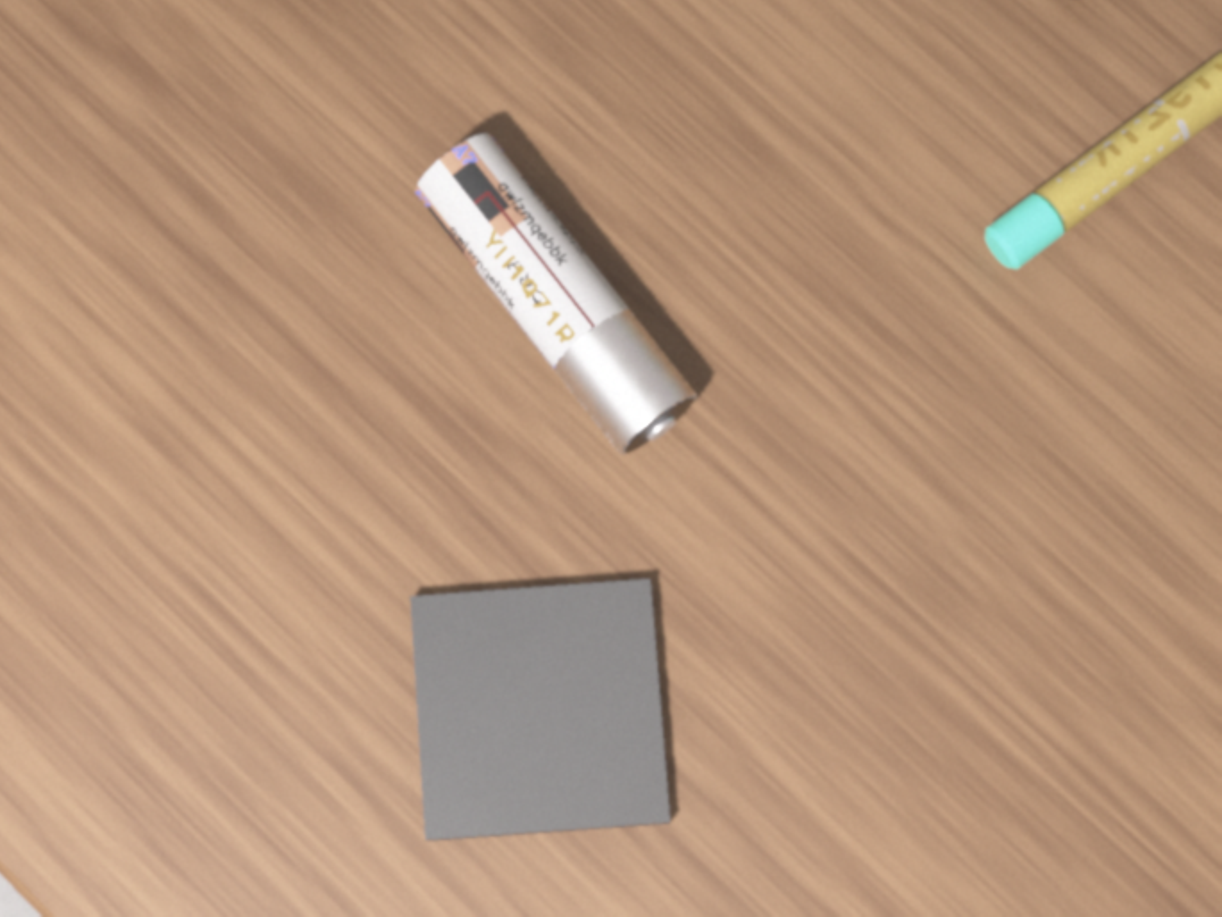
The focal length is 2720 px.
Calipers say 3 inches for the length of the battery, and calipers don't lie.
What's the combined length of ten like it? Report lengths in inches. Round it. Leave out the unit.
30
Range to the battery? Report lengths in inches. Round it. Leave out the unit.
23
